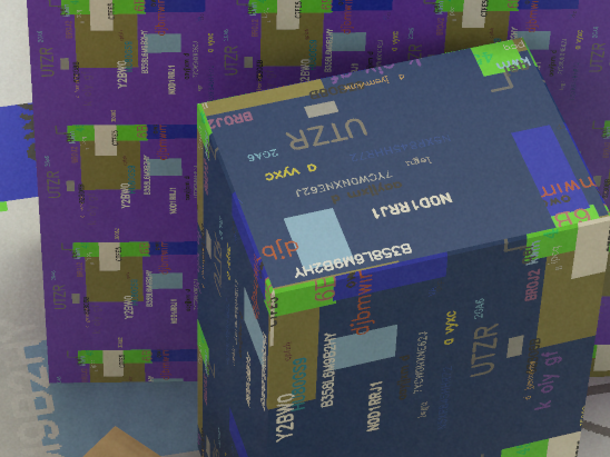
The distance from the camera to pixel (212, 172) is 32 in.
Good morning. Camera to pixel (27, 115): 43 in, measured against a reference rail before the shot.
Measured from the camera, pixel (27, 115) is 43 in away.
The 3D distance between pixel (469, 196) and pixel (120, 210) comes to 6 in.
